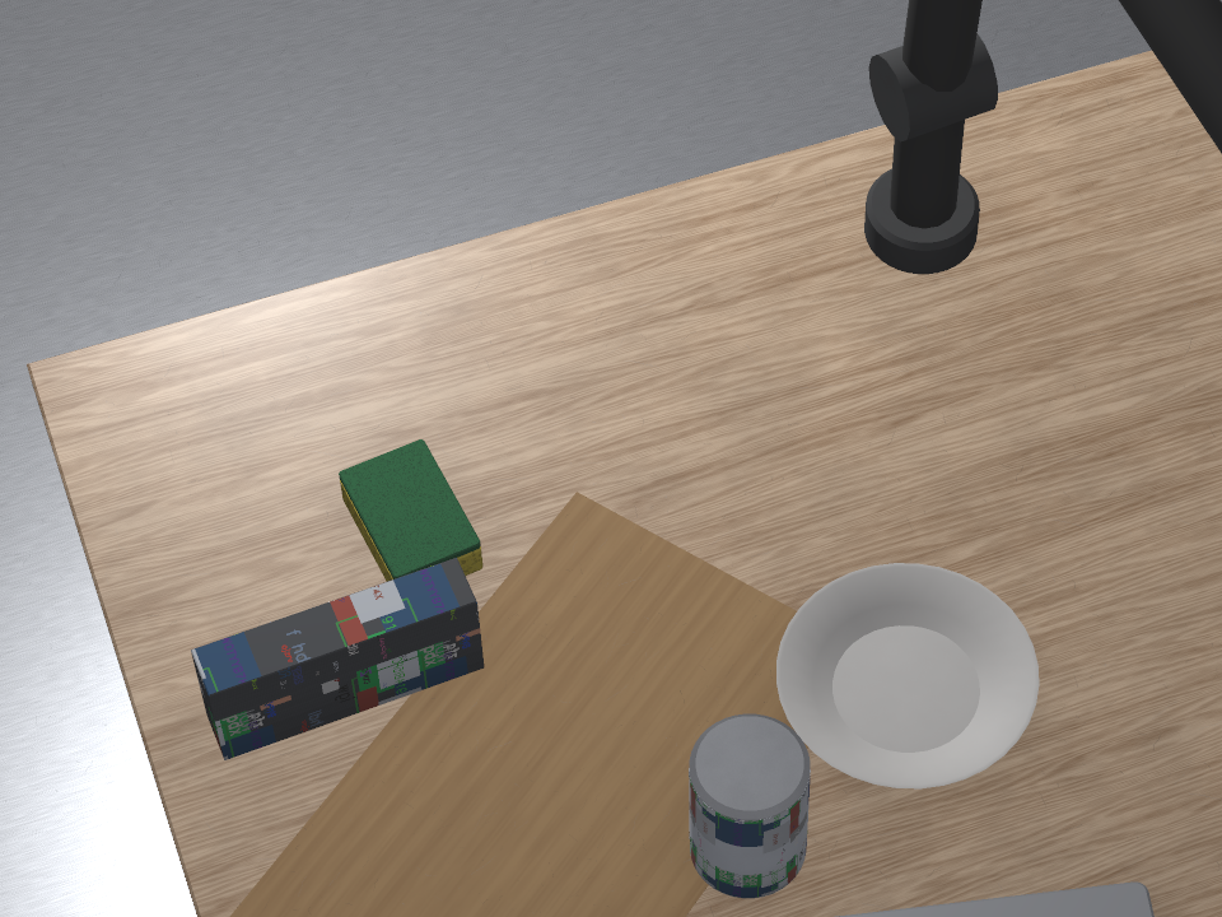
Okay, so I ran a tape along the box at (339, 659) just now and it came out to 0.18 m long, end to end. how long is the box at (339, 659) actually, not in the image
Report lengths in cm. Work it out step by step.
True size ≈ 18.0 cm (your figure)
No estimate is needed, so the answer is 18.0 cm.
